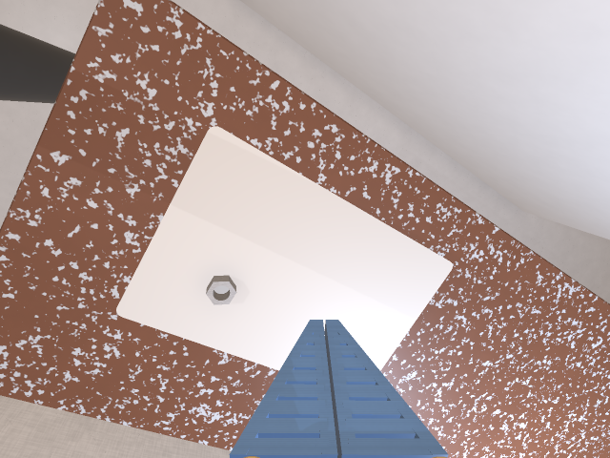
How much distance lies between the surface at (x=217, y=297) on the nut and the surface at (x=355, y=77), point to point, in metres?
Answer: I'd say 0.949 m.
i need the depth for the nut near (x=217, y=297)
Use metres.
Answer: 0.43 m or so.
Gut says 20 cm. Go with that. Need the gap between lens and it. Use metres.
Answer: Roughly 0.43 m from the viewpoint.
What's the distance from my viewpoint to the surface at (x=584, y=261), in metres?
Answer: 1.733 m, roughly.
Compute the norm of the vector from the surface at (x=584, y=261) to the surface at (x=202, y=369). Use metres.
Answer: About 2.013 m apart.
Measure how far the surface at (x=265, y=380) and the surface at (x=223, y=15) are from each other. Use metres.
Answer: It comes to 1.072 m.
